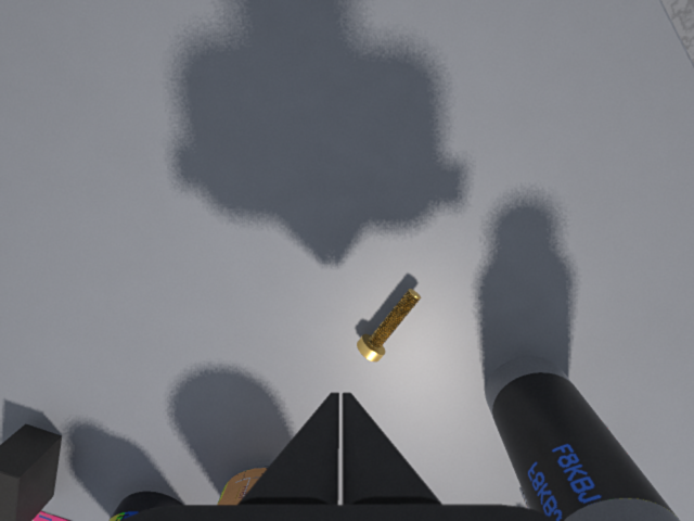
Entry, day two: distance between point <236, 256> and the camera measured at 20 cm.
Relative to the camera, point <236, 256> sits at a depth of 20 cm.
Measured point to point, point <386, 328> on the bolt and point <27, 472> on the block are 23 cm apart.
